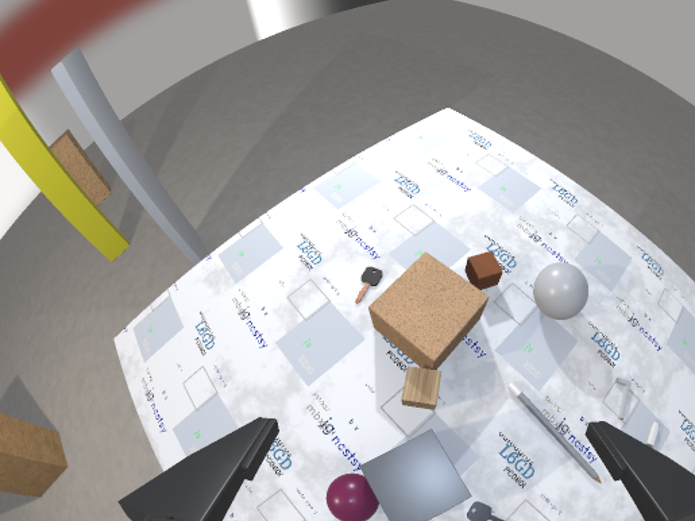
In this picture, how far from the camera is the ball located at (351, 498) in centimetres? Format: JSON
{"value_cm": 19.9}
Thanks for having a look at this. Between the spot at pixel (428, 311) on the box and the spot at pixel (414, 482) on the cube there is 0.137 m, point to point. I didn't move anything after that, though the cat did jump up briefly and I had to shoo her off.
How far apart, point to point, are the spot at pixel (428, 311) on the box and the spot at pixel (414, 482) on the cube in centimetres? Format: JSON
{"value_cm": 13.7}
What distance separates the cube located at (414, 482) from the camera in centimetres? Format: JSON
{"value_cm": 18.6}
